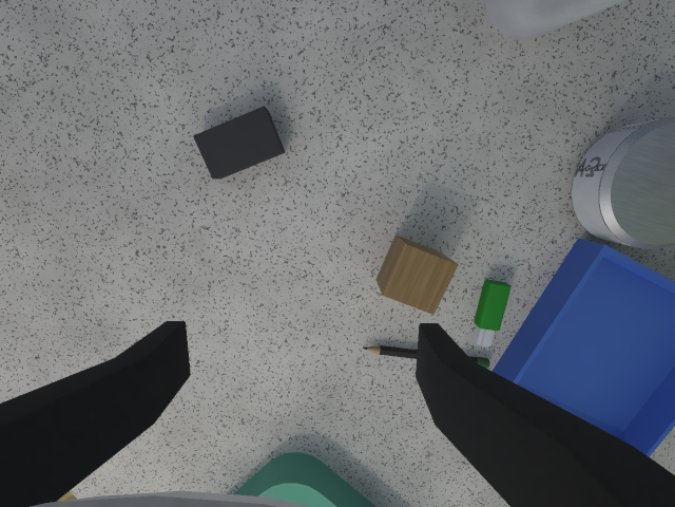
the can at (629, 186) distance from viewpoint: 8.3 inches
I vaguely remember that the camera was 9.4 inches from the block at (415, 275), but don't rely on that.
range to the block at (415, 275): 8.7 inches
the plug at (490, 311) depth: 9.9 inches
